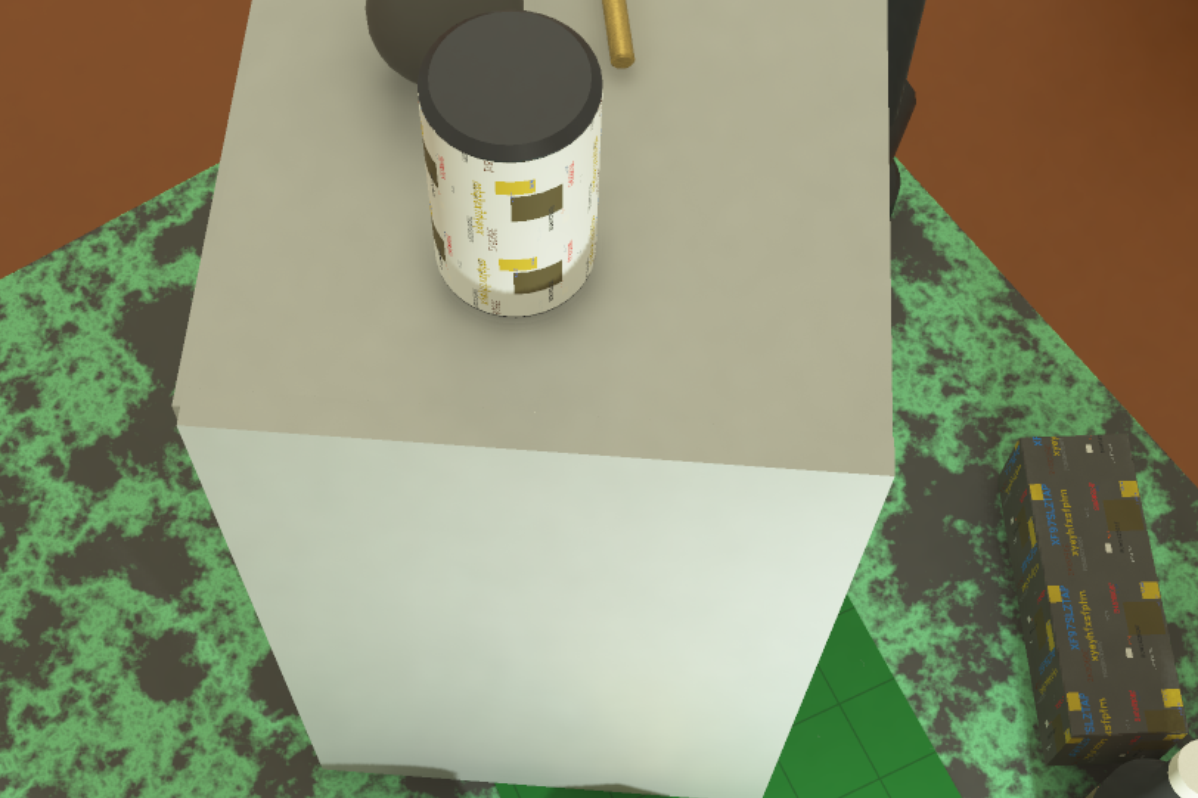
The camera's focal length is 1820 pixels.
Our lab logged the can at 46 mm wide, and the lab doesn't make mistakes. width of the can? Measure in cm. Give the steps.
Real size = 4.6 cm (as stated)
Answer: 4.6 cm
